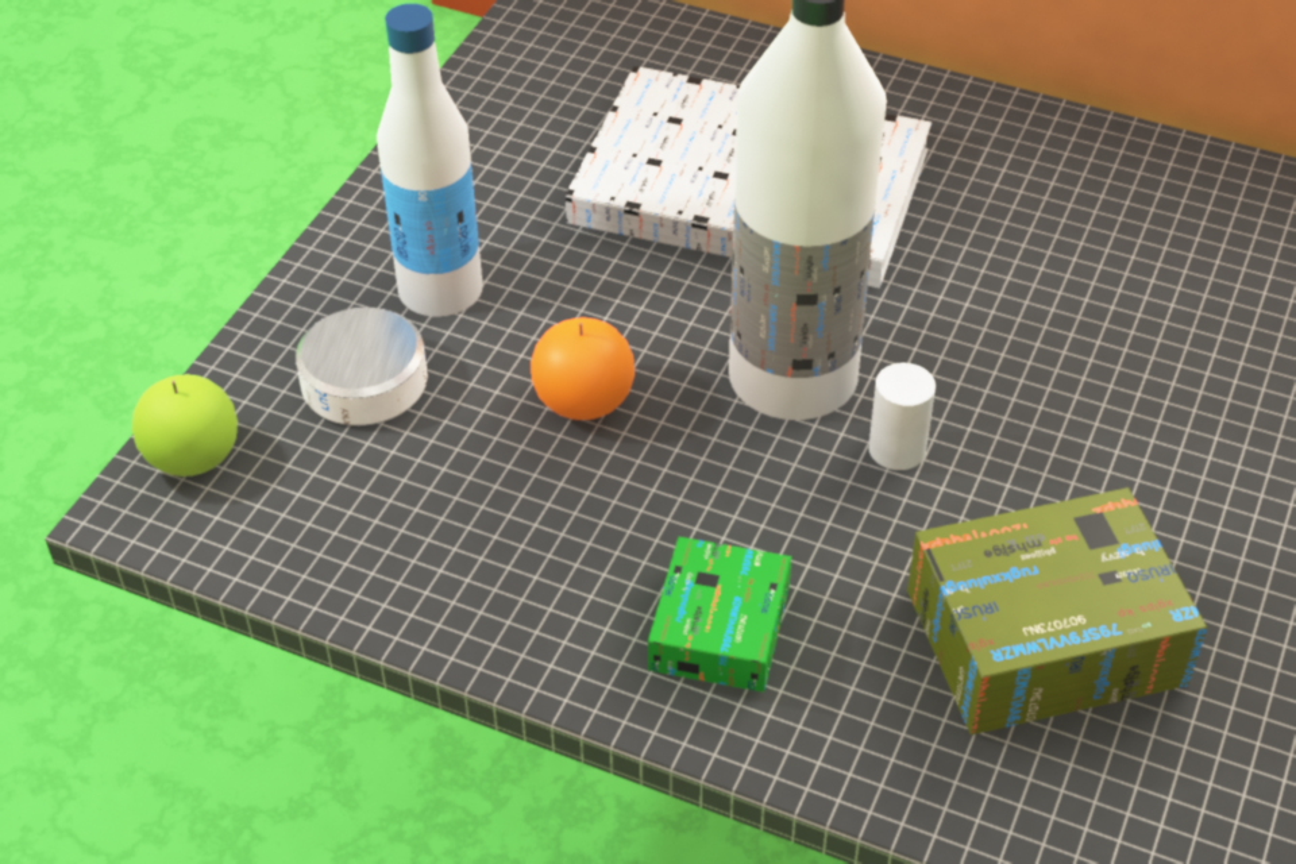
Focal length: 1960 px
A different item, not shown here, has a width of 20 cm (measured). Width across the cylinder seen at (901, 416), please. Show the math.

Depth ≈ 124.3 cm
Opposite edges: (872, 412), (929, 420)
Apparent size = √((929 - 872)² + (420 - 412)²) = 58 px
Physical size = depth × apparent size / focal length = 124.3 × 58 / 1960 = 3.7 cm
